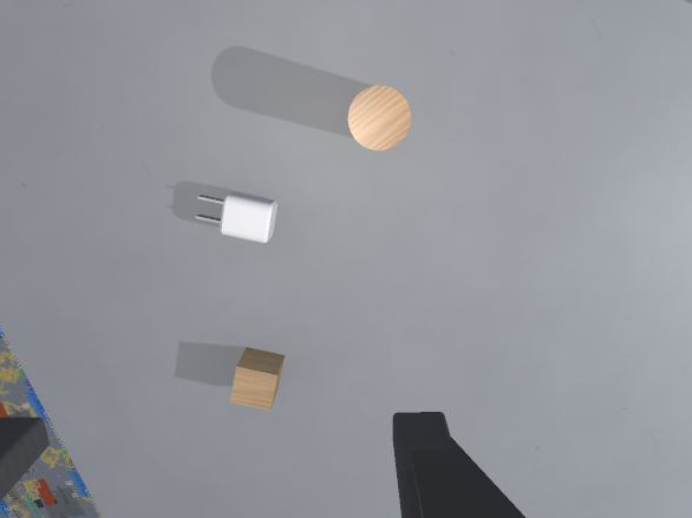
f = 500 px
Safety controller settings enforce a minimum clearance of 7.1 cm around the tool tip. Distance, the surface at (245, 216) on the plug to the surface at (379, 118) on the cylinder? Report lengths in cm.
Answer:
Approximately 10.4 cm.
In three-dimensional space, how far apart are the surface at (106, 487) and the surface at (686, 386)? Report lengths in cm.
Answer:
Approximately 44.4 cm.
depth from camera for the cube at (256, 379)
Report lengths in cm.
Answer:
Approximately 33.5 cm.
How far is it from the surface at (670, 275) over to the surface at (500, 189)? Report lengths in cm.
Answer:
Approximately 12.9 cm.
